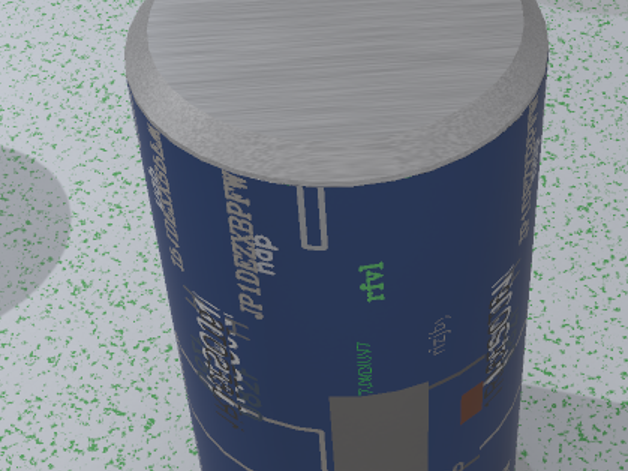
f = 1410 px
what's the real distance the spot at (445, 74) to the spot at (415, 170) 1.7 centimetres
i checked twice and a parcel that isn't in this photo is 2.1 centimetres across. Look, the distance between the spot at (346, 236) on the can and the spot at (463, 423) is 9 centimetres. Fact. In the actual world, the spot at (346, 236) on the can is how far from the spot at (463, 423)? 9 centimetres
